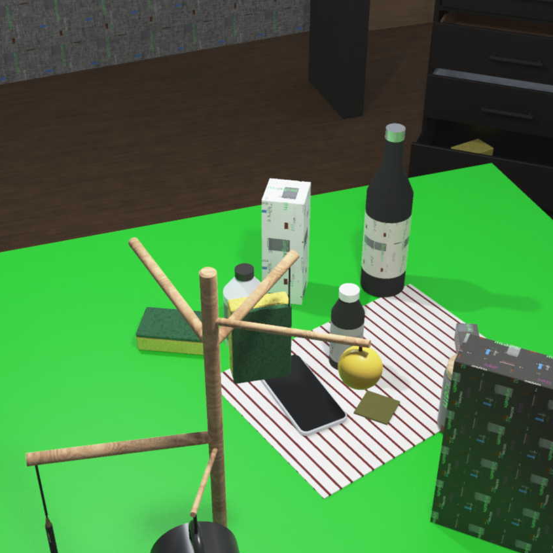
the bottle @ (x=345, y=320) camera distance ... 141 centimetres.
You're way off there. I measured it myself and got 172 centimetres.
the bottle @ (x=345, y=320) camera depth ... 172 centimetres.
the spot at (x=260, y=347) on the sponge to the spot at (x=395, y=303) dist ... 77 centimetres.
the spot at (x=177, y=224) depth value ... 220 centimetres.
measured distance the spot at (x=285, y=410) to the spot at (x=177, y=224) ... 67 centimetres.
